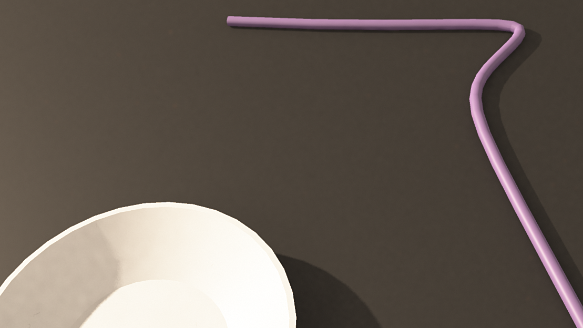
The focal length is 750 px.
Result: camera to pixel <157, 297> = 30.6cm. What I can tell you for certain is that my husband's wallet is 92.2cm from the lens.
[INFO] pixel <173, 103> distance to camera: 39cm
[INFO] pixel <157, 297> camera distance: 30.6cm
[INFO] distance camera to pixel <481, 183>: 32.6cm
